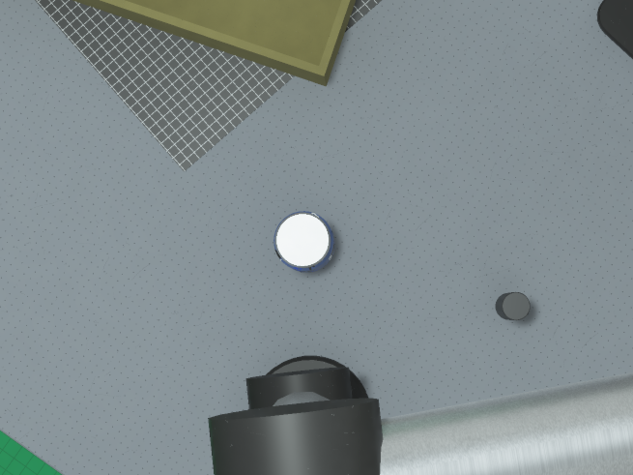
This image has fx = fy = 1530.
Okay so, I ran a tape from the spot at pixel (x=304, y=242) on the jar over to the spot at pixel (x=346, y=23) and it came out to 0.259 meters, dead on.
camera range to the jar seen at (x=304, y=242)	1.59 meters.
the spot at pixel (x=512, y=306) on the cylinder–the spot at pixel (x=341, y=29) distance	0.347 meters.
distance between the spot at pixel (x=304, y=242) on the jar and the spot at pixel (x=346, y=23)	0.259 meters.
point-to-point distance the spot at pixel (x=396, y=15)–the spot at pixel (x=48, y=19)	0.385 meters.
